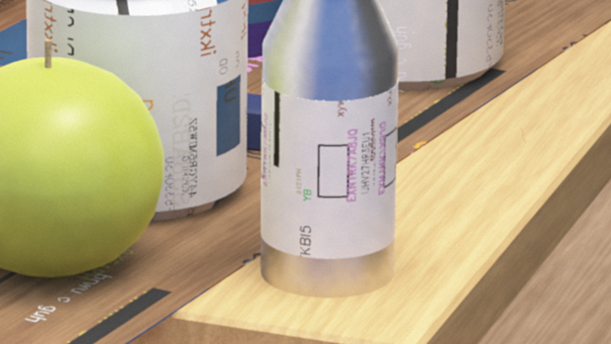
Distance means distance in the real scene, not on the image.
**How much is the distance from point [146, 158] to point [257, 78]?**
0.23 metres

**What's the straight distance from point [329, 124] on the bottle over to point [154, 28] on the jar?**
0.09 metres

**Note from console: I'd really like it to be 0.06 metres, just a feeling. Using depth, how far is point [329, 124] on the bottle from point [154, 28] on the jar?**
0.09 metres

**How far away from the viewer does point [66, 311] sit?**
1.42 metres

